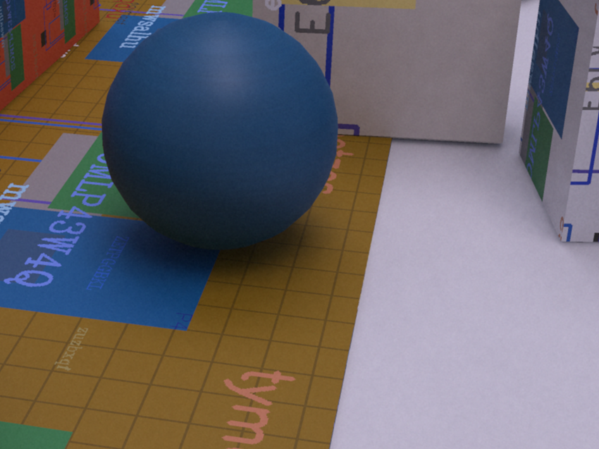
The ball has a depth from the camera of 31.3 cm.
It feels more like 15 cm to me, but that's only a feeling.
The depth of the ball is 31.3 cm.
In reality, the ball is 6.4 cm wide.
